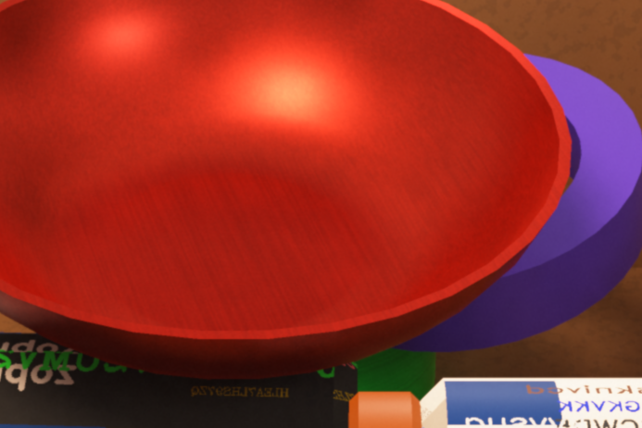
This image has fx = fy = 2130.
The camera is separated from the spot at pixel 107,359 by 0.5 m.
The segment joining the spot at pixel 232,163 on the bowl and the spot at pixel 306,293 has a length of 0.06 m.
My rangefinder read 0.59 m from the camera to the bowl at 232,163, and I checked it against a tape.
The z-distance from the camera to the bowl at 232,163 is 0.59 m.
